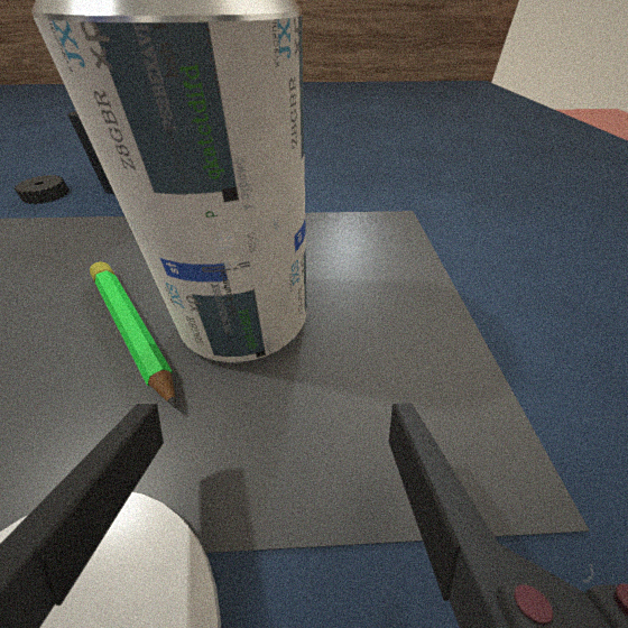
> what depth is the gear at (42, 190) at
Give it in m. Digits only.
0.254
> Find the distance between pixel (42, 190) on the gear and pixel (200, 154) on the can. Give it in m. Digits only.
0.266
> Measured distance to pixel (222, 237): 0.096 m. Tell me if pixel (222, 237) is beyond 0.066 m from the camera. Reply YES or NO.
YES
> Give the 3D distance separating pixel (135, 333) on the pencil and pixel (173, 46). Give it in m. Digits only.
0.116
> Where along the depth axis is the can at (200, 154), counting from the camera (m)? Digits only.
0.079
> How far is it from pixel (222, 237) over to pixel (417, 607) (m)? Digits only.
0.121
